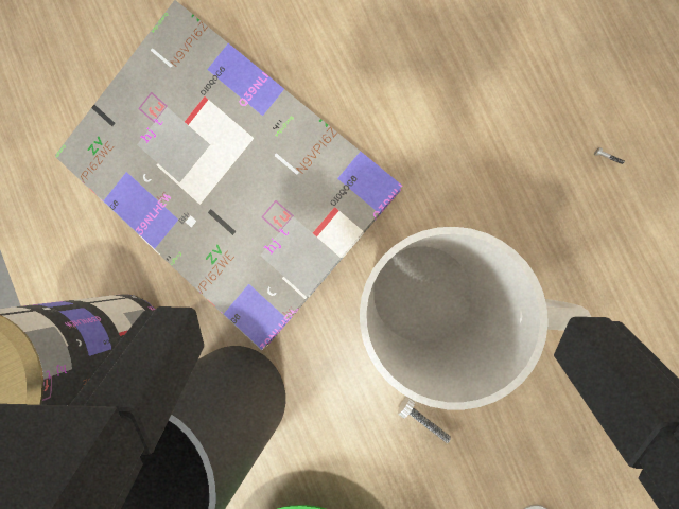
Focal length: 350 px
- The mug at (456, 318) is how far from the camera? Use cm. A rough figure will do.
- approximately 25cm
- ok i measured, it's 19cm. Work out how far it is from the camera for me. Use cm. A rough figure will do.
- 19cm
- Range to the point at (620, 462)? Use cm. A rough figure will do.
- approximately 18cm
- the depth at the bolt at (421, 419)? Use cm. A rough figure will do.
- approximately 19cm
